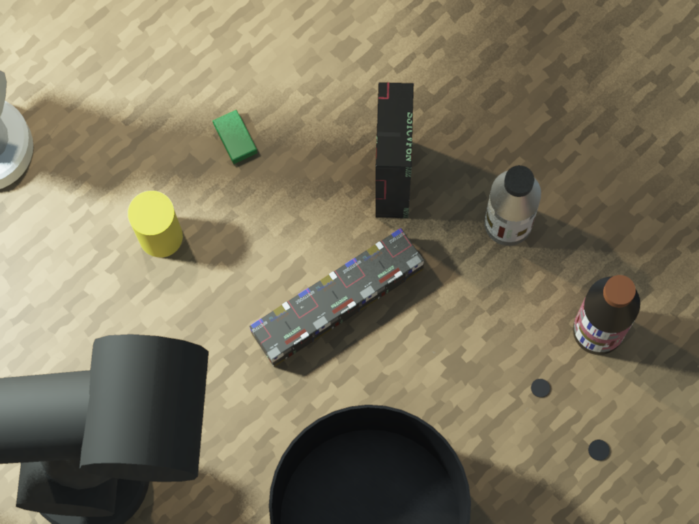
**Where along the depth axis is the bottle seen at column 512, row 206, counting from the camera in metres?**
1.8

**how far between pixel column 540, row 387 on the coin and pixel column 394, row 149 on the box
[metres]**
0.3

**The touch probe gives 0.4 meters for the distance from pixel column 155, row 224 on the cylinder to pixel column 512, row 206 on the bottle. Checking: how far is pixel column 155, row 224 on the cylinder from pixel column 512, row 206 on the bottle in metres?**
0.4

